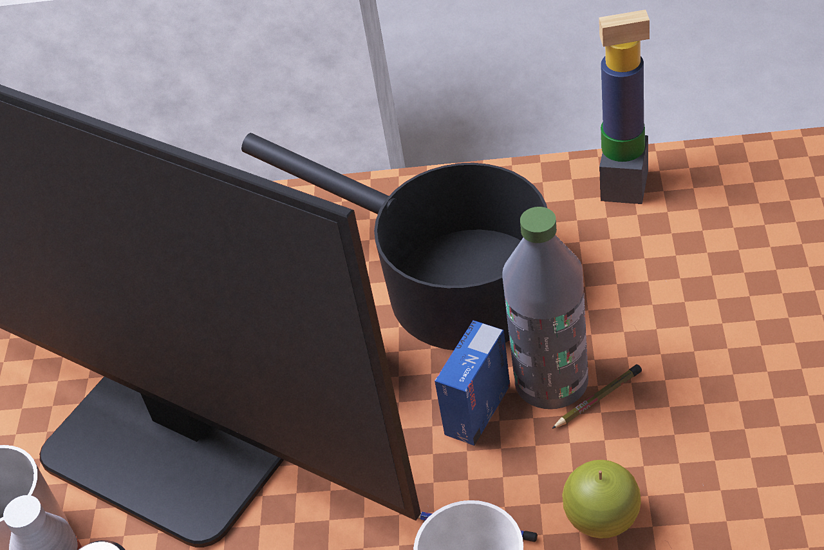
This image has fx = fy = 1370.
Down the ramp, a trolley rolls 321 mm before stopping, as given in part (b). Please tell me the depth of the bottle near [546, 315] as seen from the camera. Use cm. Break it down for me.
Actual size ≈ 6.8 cm
Opposite edges: (506, 311), (583, 304)
Apparent size = √((583 − 506)² + (311 − 304)²) = 77 px
Distance from the camera = focal length × actual size ÷ apparent size = 1370 × 6.8 ÷ 77 = 121.0 cm
